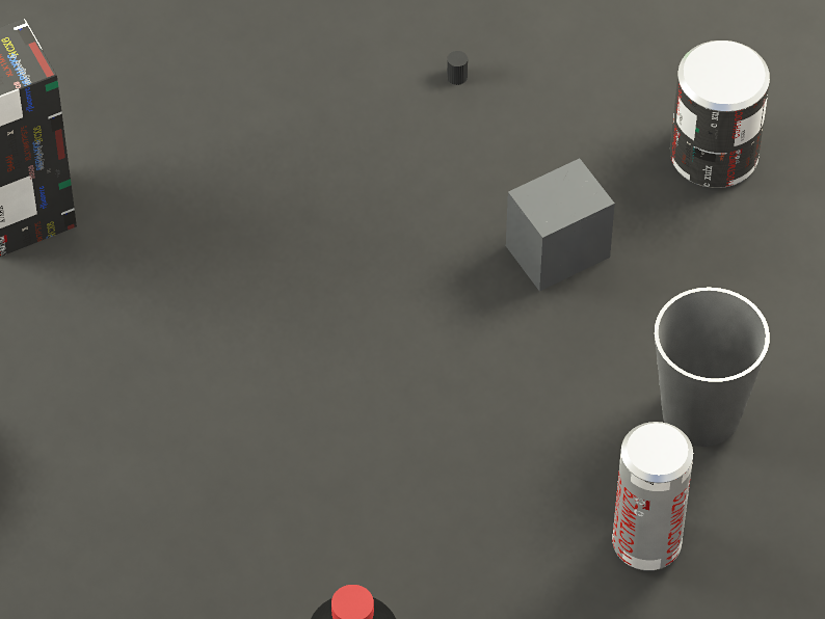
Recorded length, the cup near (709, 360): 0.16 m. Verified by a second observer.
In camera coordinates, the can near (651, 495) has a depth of 3.12 m.
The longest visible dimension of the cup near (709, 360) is 0.16 m.
